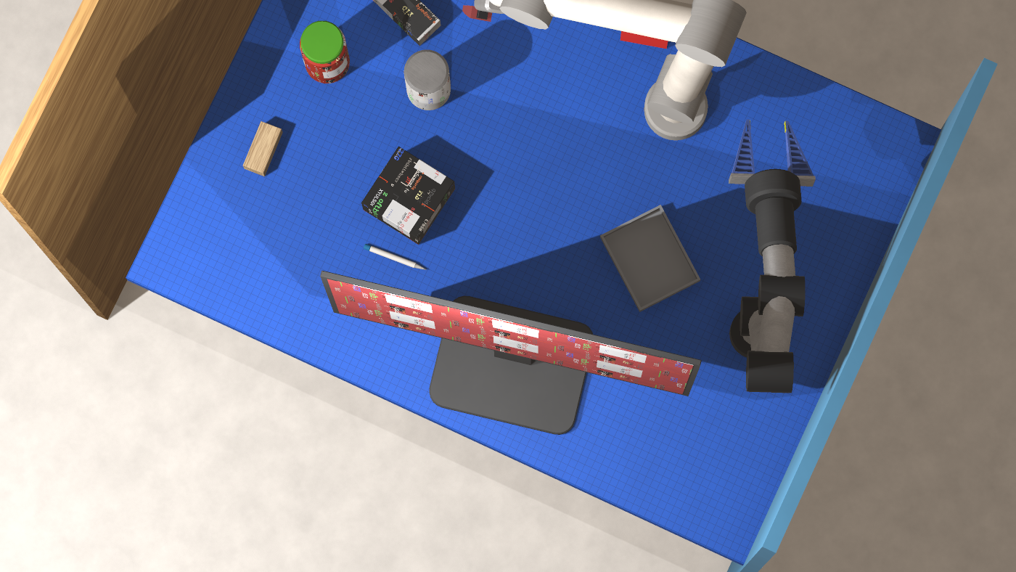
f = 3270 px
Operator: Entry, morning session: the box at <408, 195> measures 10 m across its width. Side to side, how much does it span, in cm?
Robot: Roughly 10 cm. The 10 m figure must have the wrong number or unit.
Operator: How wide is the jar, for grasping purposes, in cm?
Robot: 7 cm
